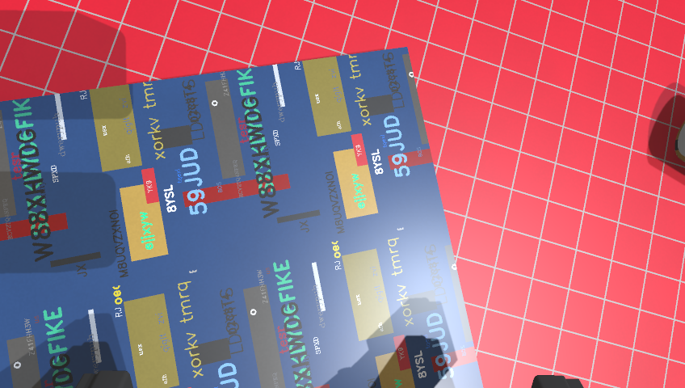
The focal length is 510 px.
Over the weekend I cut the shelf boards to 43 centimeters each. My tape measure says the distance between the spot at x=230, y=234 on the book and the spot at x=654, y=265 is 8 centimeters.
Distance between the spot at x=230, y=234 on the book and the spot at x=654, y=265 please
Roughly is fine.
8 centimeters.

